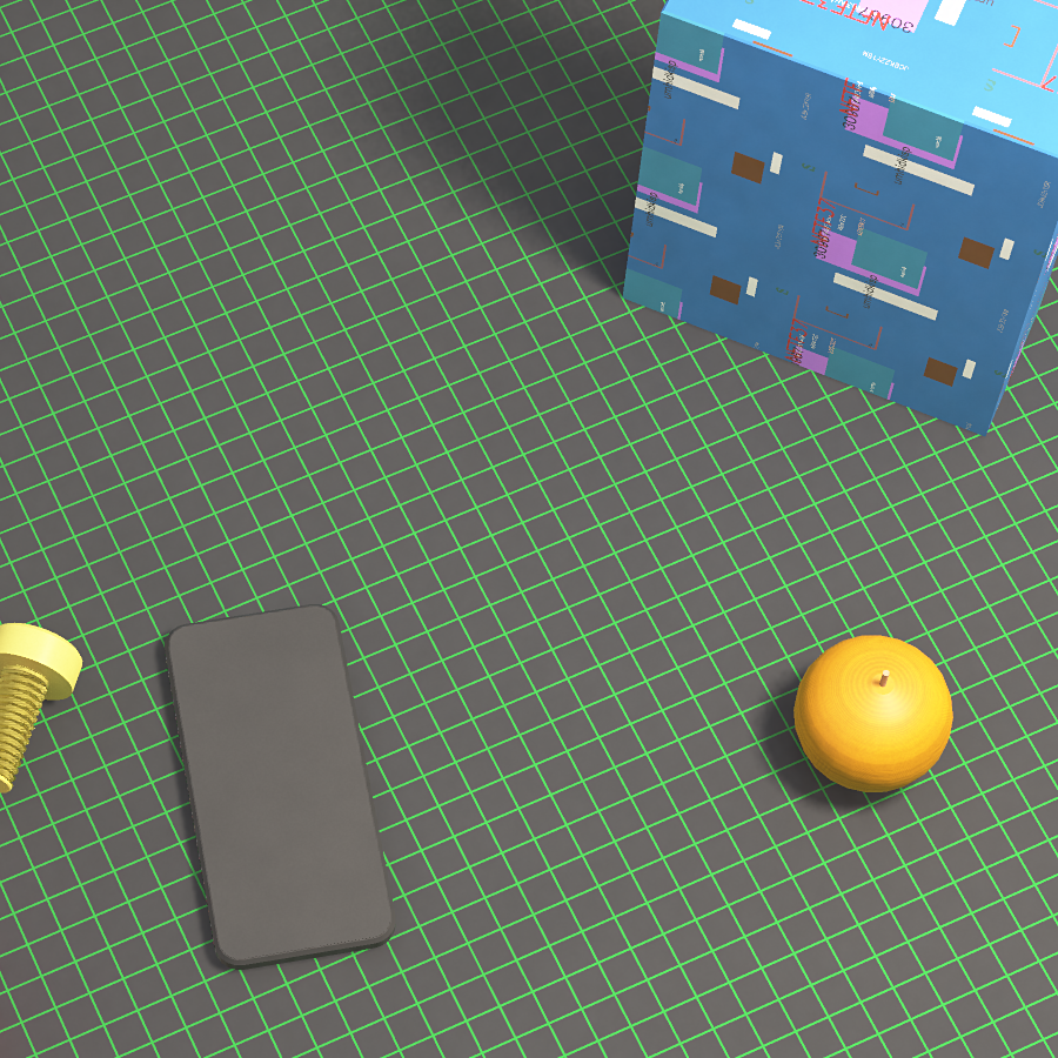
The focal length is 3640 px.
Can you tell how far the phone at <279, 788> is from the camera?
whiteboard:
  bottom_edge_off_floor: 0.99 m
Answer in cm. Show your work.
Real size ≈ 7.0 cm
Opposite edges: (189, 801), (367, 771)
Size in the image = sqrt((367 - 189)^2 + (801 - 771)^2) = 181 px
Distance from the camera = focal length * real size / size in the image = 3640 * 7.0 / 181 = 140.8 cm
